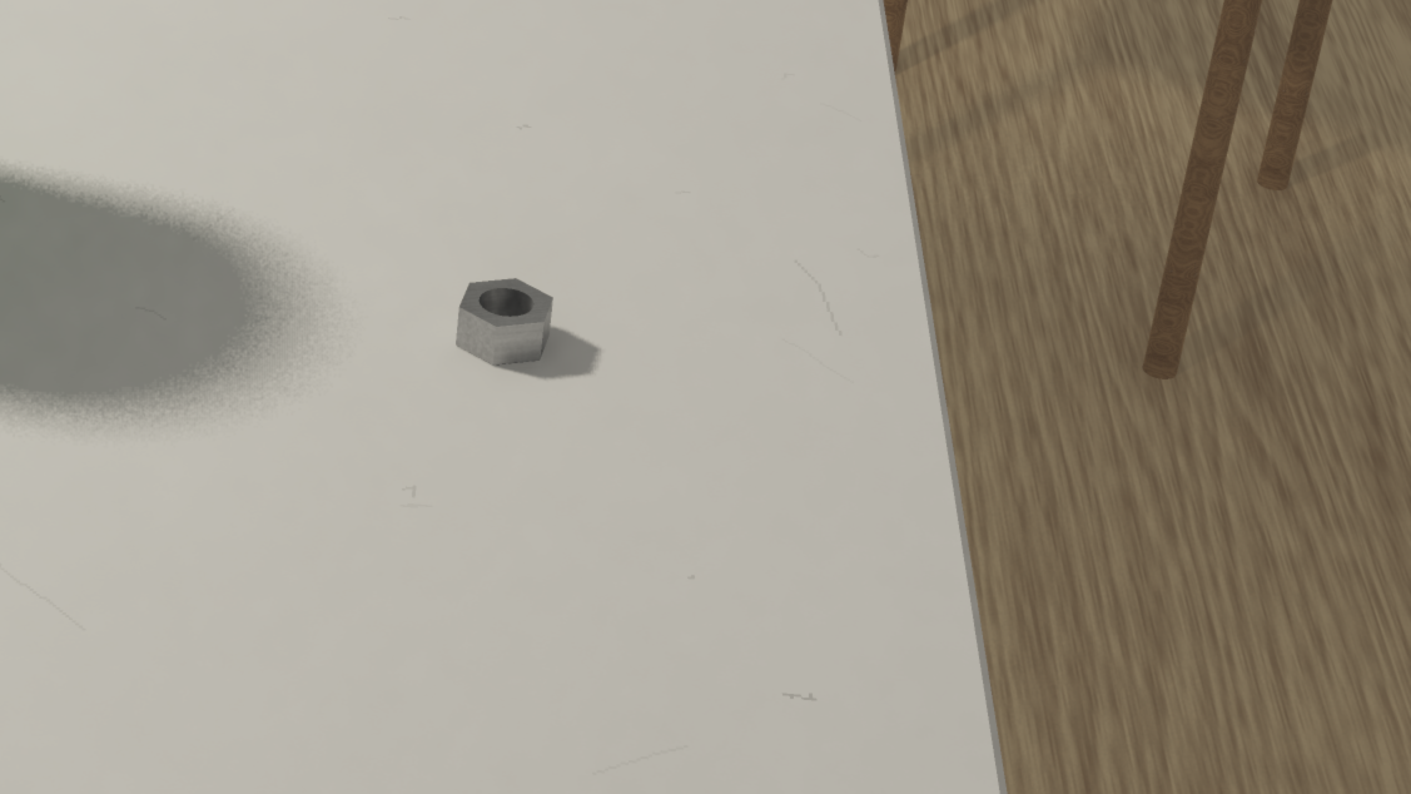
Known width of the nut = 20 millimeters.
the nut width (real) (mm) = 20
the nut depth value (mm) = 701
